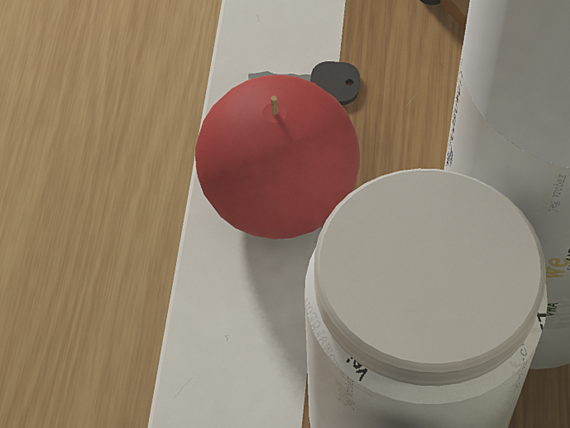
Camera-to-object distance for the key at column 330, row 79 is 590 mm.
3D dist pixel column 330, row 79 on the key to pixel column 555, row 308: 185 mm
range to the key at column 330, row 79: 590 mm
